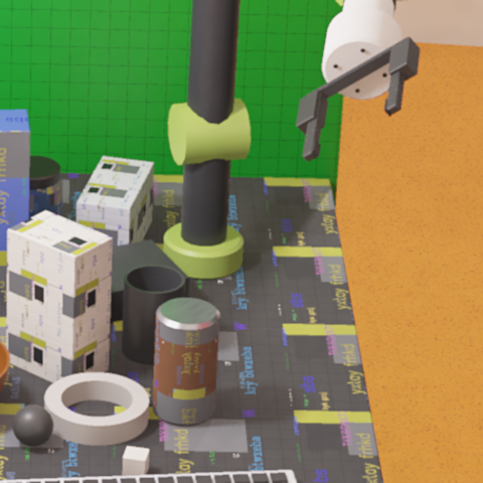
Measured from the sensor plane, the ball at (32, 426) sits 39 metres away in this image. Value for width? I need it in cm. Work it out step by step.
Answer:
39 metres can't be right, so I'll go by the picture.
Depth: about 272.2 cm
Edge pixels: (12, 425), (52, 425)
Size in the image = 52 - 12 = 40 px
Focal length: about 2650 px
Real size = depth * size in the image / focal length = 272.2 * 40 / 2650 = 4.1 cm
